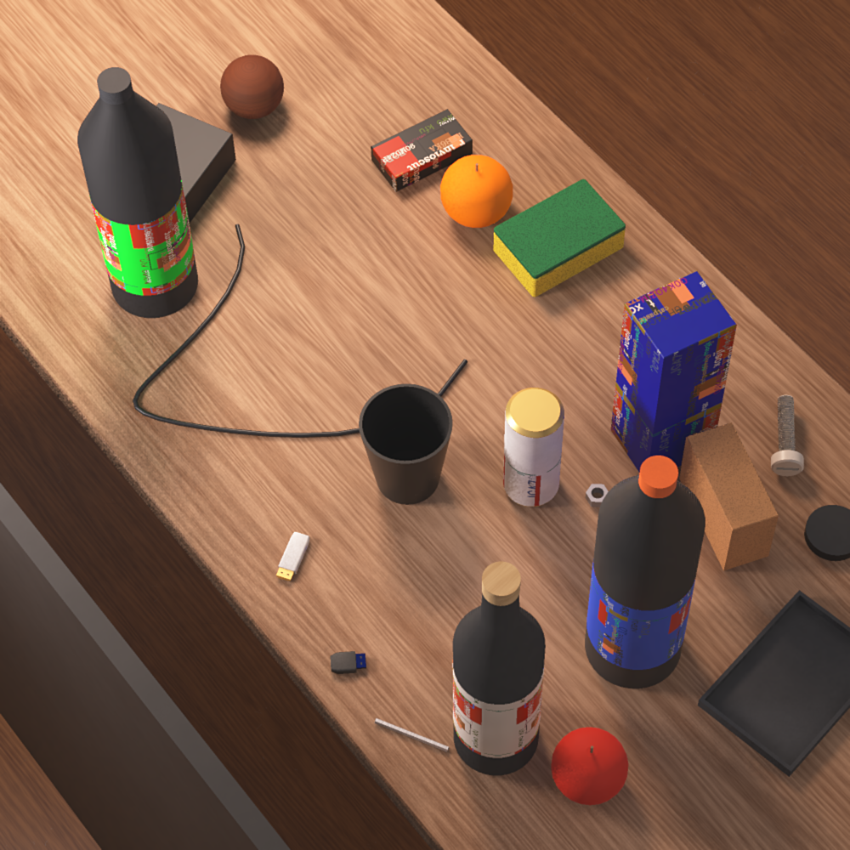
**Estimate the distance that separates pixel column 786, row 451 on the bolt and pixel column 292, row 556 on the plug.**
Around 0.47 meters.

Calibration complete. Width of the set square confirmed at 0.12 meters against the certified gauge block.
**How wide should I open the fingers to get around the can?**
Around 0.05 meters.

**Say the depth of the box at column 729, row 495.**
Around 2.02 meters.

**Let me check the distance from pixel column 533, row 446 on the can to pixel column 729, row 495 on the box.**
Around 0.18 meters.

